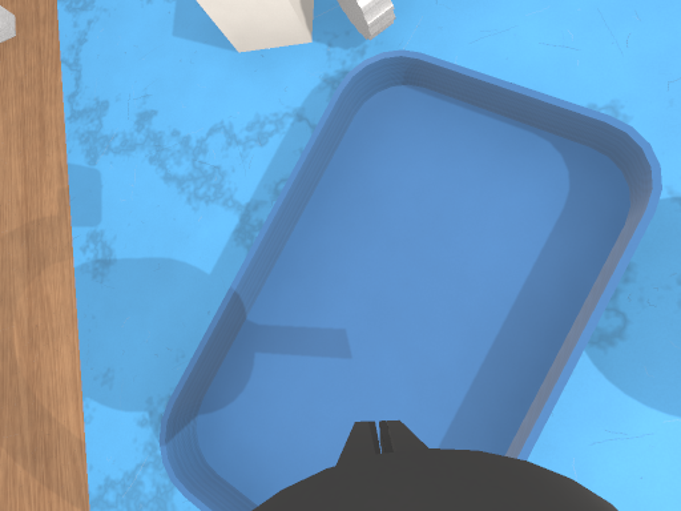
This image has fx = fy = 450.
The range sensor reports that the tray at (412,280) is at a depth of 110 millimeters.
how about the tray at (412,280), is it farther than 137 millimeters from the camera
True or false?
False.
